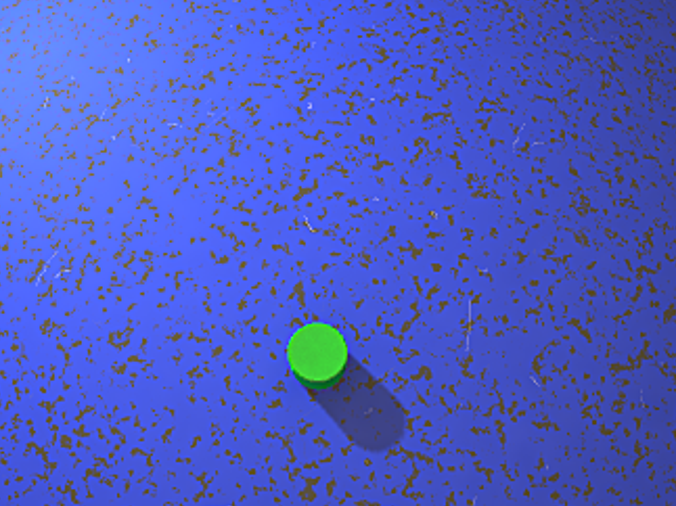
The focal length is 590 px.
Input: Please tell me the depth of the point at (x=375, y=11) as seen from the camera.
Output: Roughly 0.53 m.
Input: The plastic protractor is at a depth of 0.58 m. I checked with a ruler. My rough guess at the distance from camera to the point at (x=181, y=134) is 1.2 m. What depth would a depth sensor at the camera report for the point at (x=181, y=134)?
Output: Approximately 0.48 m.
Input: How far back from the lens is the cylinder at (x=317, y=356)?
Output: The depth is 0.37 m.
